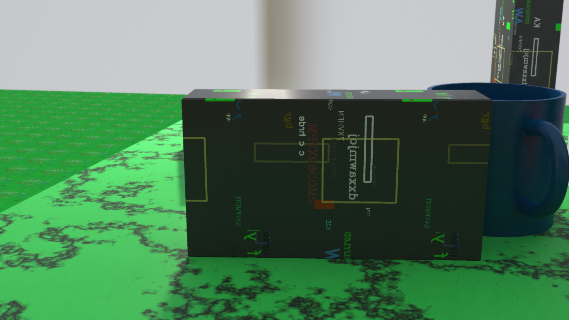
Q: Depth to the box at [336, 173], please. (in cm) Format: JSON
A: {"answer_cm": 37.4}
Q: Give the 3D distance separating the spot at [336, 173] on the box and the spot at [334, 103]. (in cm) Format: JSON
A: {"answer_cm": 4}
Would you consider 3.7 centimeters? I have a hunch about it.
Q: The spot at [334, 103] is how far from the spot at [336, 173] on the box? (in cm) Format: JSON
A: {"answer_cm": 4}
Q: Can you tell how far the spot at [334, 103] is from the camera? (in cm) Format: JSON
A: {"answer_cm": 36.4}
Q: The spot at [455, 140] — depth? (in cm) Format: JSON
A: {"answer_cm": 36.6}
